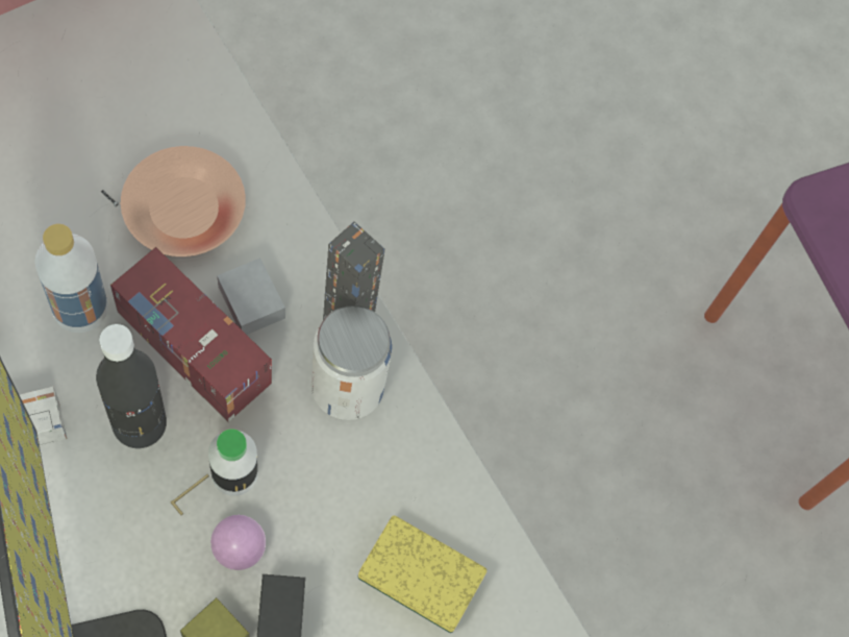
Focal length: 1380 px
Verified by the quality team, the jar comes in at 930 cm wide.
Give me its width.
It looks closer to 8 cm, so I'd double-check that 930 cm.

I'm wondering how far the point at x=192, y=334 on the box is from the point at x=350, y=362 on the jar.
~18 cm.

